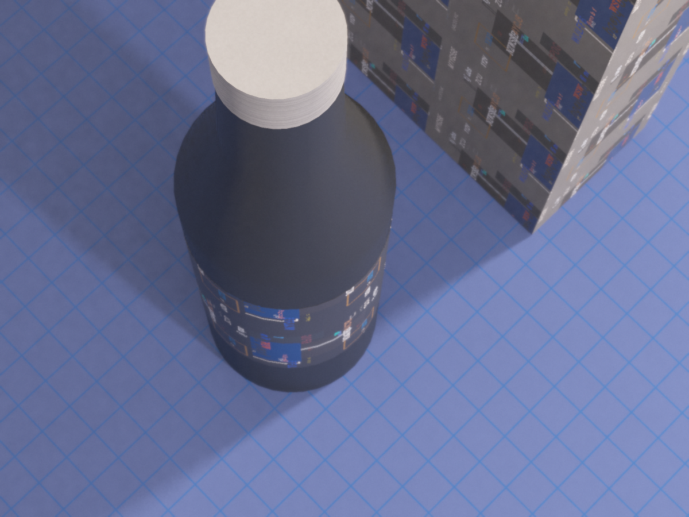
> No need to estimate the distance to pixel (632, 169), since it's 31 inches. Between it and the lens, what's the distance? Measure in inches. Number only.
31
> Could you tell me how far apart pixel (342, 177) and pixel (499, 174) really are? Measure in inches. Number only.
9.1
